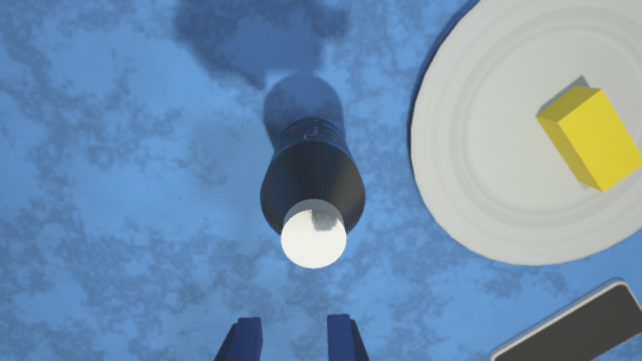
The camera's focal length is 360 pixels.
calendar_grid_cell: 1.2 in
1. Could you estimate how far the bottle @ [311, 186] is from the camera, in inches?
7 in
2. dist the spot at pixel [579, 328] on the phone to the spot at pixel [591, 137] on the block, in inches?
9 in
